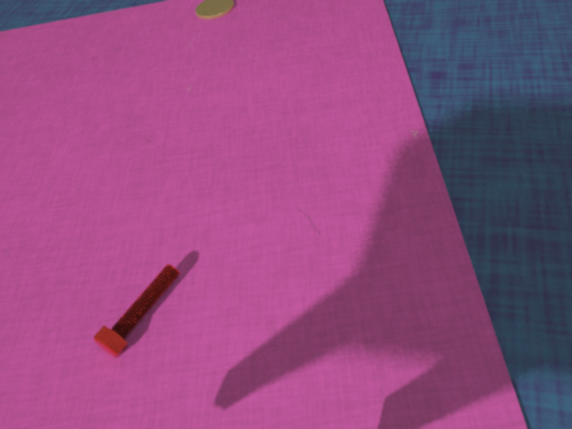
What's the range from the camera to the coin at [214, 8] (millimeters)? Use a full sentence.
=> The distance between the lens and the coin at [214, 8] is 314 millimeters.
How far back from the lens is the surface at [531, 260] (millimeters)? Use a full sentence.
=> The surface at [531, 260] is at a depth of 166 millimeters.
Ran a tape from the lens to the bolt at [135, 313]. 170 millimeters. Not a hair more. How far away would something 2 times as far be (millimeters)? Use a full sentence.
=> It works out to 340 millimeters.
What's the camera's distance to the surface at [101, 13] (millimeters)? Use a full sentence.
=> The camera sees the surface at [101, 13] at a depth of 337 millimeters.
